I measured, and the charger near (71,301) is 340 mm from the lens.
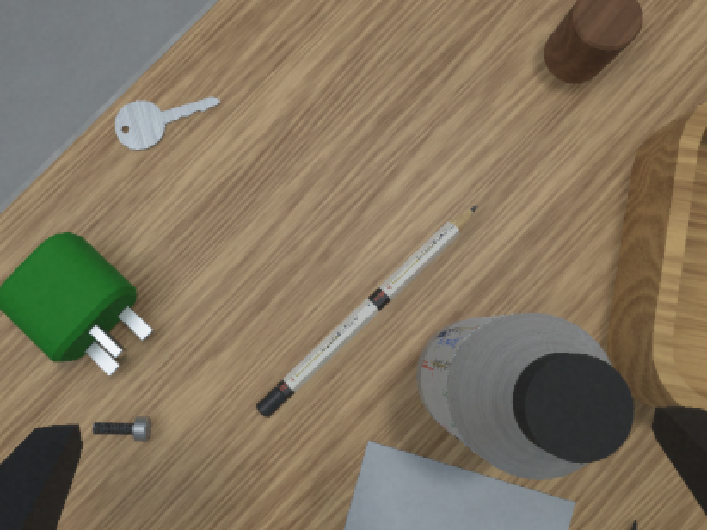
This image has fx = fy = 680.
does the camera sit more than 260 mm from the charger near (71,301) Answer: yep
